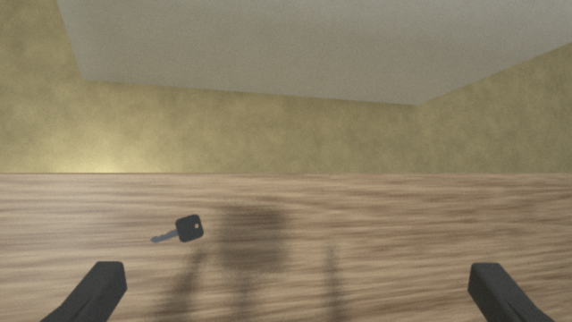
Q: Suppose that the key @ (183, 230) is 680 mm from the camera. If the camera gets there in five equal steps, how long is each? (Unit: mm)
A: That comes to 136 mm.
